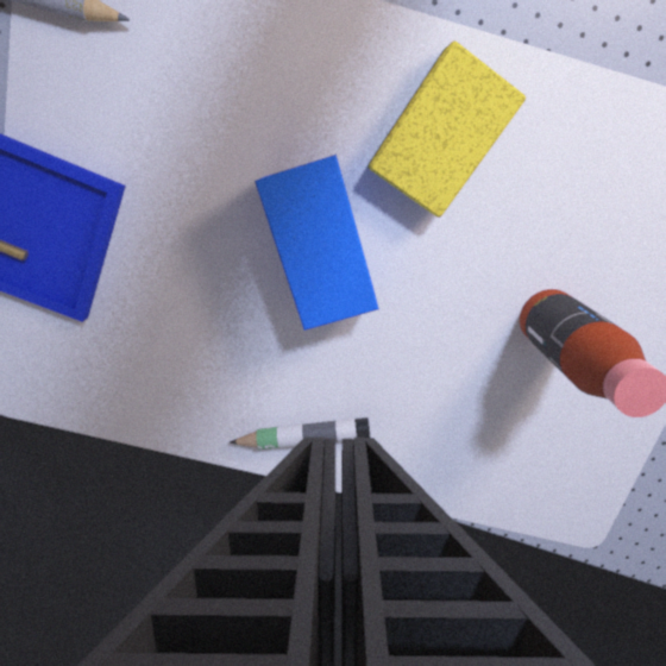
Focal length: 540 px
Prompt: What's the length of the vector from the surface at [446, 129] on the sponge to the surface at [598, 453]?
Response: 30.6 centimeters.

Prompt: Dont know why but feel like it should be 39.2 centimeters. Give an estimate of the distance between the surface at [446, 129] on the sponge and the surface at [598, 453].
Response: 30.6 centimeters.

